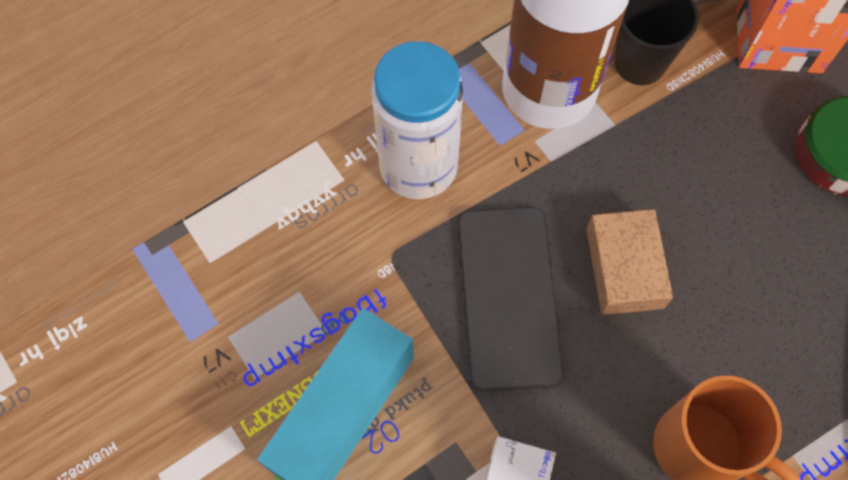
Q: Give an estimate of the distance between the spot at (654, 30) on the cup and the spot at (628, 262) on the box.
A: 23.5 cm
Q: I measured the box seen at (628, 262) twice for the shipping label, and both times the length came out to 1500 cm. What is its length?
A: I think there's been a mix-up: it looks like 8.3 cm, not 1500 cm.
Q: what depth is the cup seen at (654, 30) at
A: 88.8 cm
